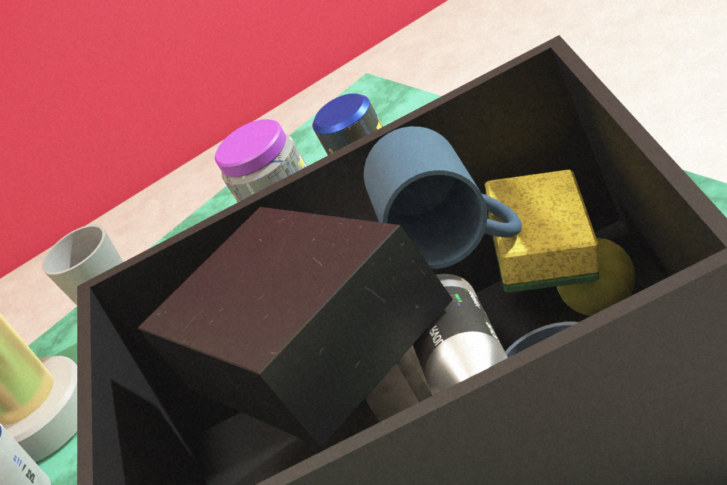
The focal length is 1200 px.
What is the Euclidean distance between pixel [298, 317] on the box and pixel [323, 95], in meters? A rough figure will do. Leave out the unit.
2.72
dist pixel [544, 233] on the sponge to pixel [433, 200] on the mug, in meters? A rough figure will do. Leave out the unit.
0.09
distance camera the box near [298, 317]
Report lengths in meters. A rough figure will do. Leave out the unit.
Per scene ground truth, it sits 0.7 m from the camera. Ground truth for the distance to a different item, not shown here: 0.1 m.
0.7
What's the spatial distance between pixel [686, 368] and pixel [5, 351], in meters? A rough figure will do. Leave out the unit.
0.61
